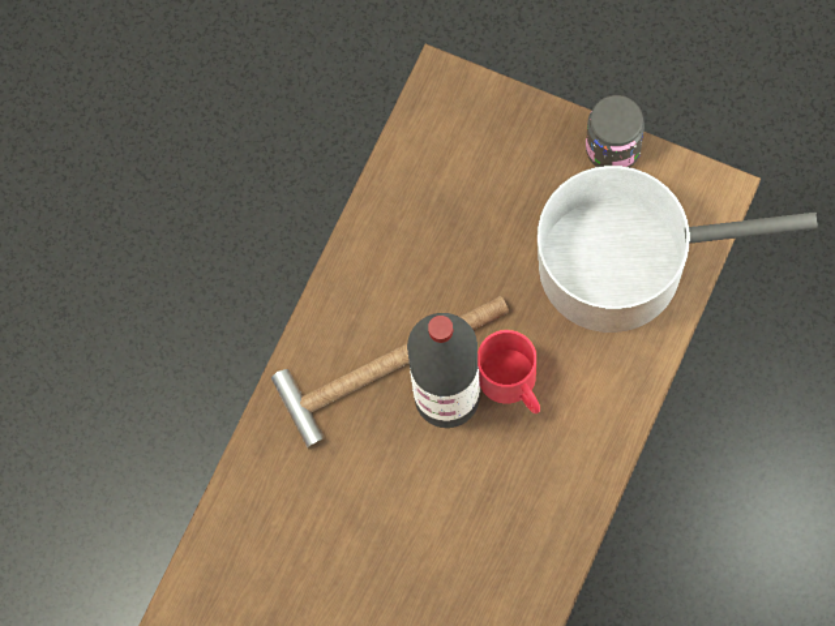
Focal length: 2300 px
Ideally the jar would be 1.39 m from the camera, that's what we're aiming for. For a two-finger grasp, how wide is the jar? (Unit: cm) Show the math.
Depth ~ 309.2 cm
Endpoints: (588, 130), (642, 132)
Span in pixels = sqrt((642 - 588)**2 + (132 - 130)**2) = 54 px
Physical span = depth * span in pixels / focal length = 309.2 * 54 / 2300 = 7.3 cm
